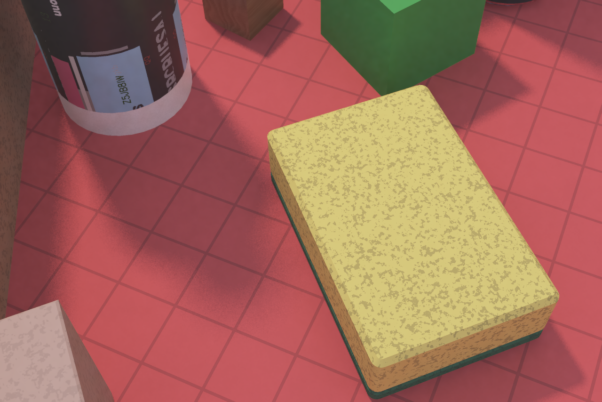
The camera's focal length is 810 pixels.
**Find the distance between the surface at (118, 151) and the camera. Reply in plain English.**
Looks like 347 mm.

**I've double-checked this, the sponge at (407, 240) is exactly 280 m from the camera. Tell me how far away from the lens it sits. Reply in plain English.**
That 280 m doesn't fit this picture. I'd estimate 282 mm.

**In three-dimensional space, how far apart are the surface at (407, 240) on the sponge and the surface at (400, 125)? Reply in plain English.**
About 52 mm, straight-line.

